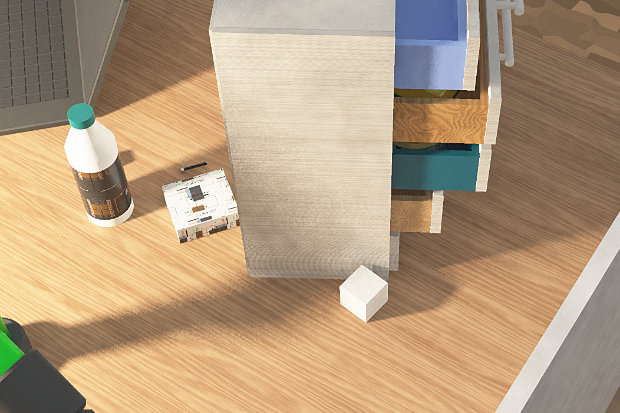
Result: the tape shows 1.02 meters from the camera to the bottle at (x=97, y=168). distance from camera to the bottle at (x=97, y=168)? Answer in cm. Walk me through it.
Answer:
Distance: about 102.0 cm, as given
There's nothing to calculate: the depth is 102.0 cm.
